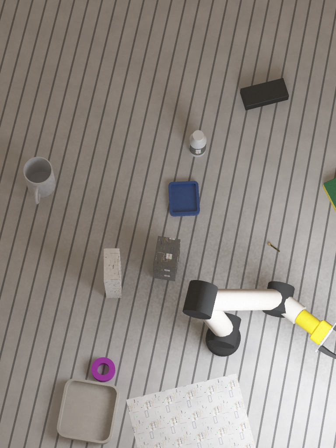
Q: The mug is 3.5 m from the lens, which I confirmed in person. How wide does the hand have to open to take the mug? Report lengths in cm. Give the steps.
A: Depth ≈ 350.0 cm (from the question)
Opposite edges: (27, 183), (53, 175)
Size in the image = √((53 - 27)² + (183 - 175)²) = 27 px
Focal length ≈ 1310 px
Real size = depth · size in the image / focal length = 350.0 · 27 / 1310 = 7.2 cm
